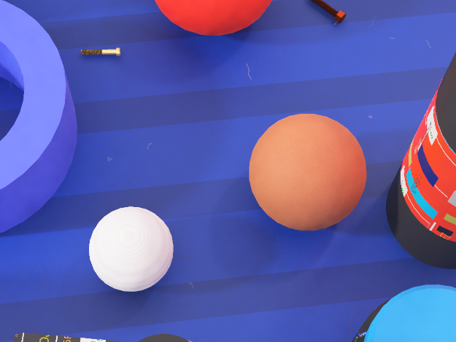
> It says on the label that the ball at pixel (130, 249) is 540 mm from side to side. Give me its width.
540 mm can't be right. It looks like about 39 mm.
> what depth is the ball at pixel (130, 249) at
435 mm
